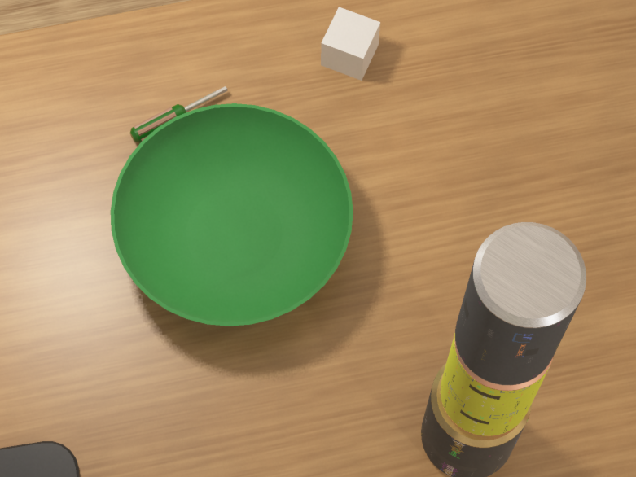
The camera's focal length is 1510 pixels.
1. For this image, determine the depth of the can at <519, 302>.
86.8 cm
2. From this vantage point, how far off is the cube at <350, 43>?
129.3 cm
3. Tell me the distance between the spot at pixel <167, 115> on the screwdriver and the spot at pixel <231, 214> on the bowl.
10.4 cm
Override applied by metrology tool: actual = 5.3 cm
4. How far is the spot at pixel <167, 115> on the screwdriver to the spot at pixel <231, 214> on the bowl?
5.3 cm
